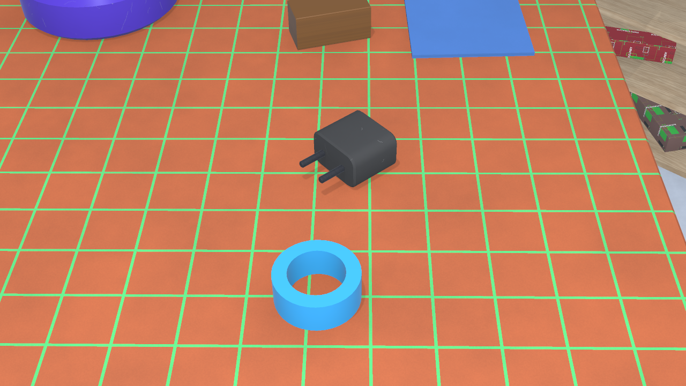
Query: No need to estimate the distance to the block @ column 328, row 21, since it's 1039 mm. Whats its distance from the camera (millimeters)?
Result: 1039 mm
